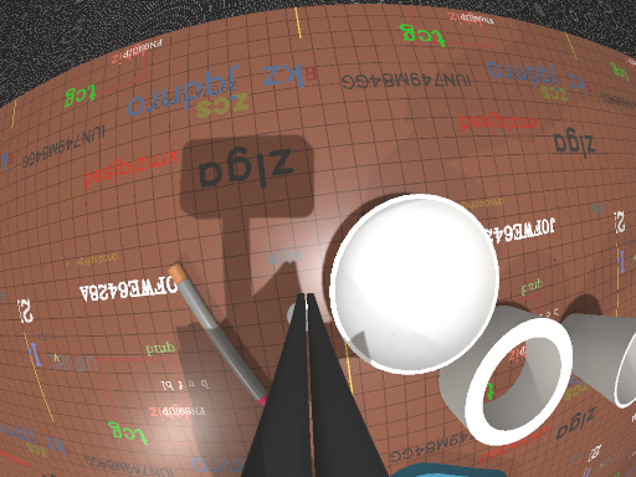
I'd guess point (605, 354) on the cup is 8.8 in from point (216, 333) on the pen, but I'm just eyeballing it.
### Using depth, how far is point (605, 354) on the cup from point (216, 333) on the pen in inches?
approx. 11.5 in

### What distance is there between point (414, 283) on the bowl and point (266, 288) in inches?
approx. 4.1 in

